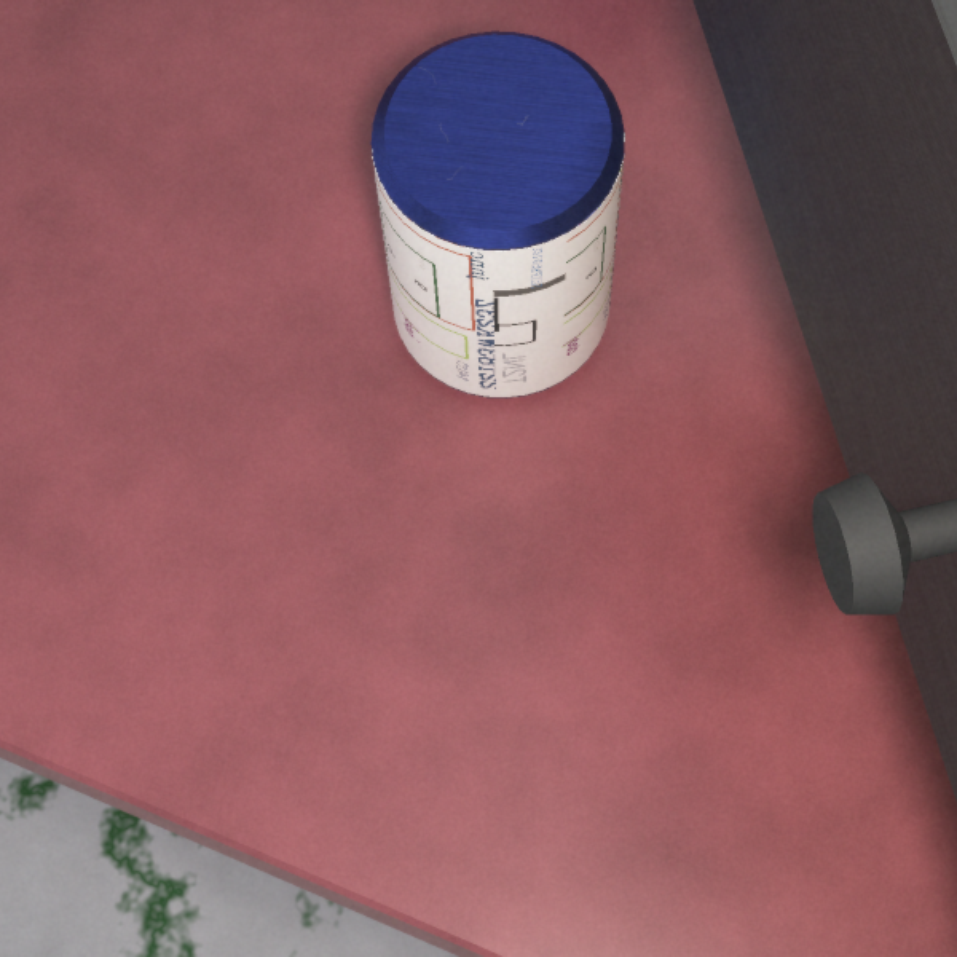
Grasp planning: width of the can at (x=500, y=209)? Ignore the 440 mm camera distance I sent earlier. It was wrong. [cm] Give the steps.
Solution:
Distance: about 55.3 cm
Endpoints: (380, 215), (618, 215)
Span in the image = 618 - 380 = 238 px
Focal length: about 1880 px
Actual span = distance * span in the image / focal length = 55.3 * 238 / 1880 = 7.0 cm
